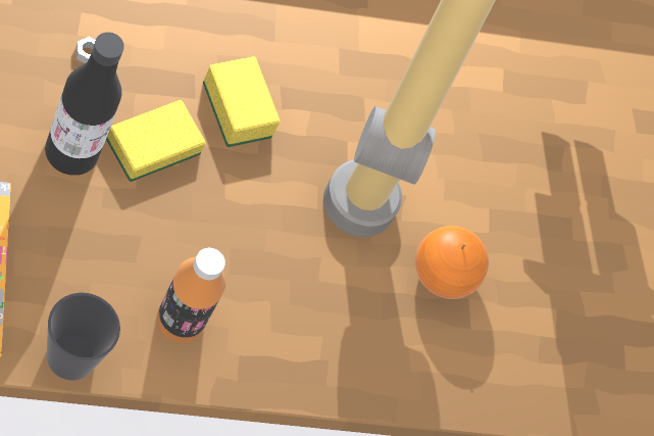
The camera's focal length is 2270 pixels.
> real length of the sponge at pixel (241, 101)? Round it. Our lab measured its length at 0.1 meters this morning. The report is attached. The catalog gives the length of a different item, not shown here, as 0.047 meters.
0.1 meters
